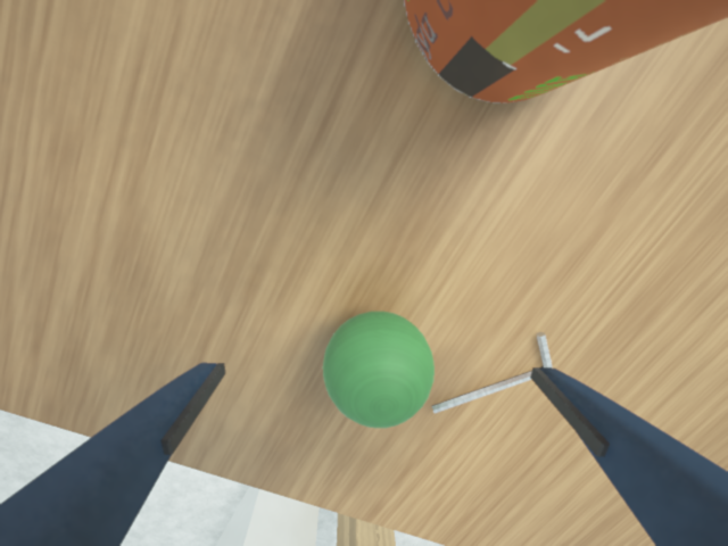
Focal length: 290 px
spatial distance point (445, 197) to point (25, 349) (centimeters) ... 19.6
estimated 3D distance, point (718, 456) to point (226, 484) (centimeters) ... 164.3
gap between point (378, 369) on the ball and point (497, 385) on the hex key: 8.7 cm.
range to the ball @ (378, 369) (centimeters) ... 9.6
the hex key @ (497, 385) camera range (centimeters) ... 14.8
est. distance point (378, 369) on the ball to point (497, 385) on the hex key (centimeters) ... 8.7
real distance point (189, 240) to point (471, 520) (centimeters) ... 23.4
